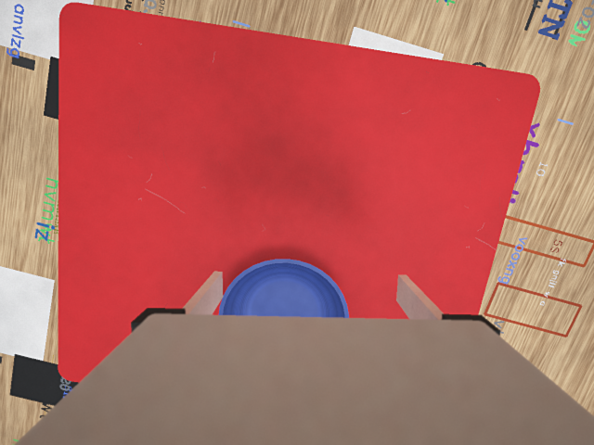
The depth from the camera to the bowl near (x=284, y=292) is 25 centimeters.
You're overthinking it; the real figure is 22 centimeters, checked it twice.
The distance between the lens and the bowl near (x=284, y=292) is 22 centimeters.
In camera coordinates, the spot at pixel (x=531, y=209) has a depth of 21 centimeters.
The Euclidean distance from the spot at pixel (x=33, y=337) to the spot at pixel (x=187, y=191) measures 16 centimeters.
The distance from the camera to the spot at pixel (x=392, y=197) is 21 centimeters.
